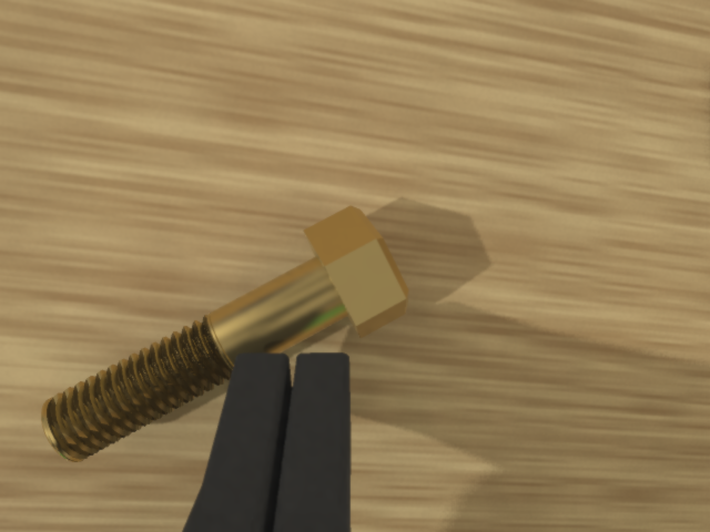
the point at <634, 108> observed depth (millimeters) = 108
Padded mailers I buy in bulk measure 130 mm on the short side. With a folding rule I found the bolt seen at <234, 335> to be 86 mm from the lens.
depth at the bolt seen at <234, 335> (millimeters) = 86
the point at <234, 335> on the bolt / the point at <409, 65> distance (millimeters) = 57
